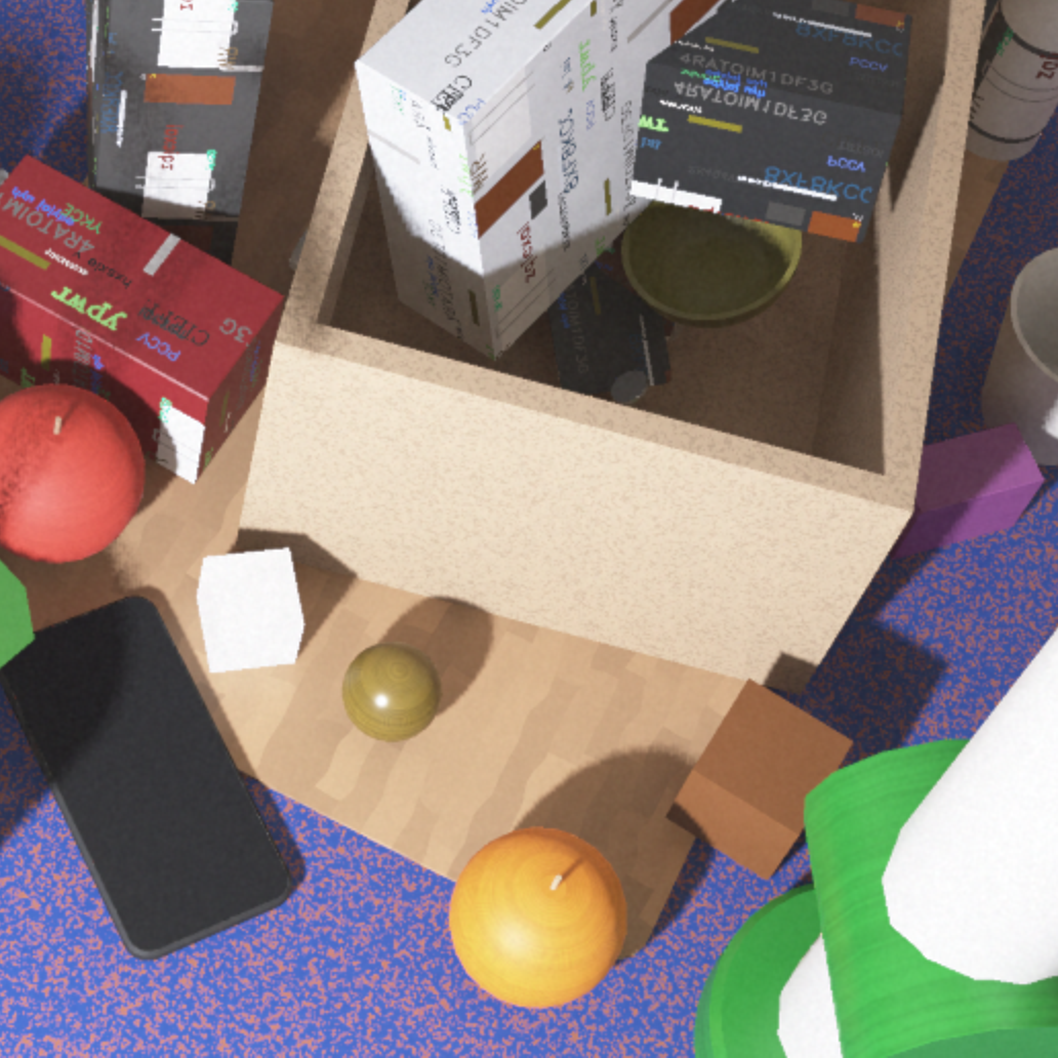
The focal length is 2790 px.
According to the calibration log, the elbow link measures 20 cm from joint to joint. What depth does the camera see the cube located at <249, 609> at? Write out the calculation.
Actual size ~ 4.1 cm
Edges: (201, 616), (297, 604)
Apparent size = sqrt((297 - 201)**2 + (616 - 604)**2) = 97 px
Depth = focal length * actual size / apparent size = 2790 * 4.1 / 97 = 117.9 cm
